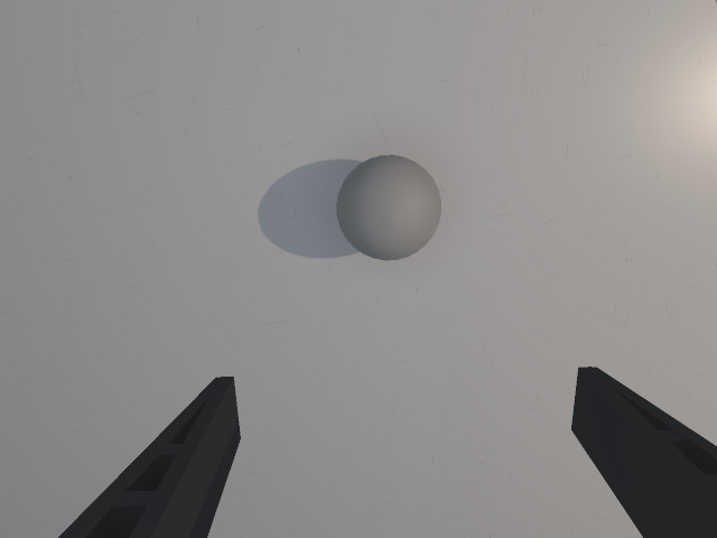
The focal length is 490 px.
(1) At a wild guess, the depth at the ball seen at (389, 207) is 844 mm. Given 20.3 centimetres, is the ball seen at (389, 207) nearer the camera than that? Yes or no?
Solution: No.
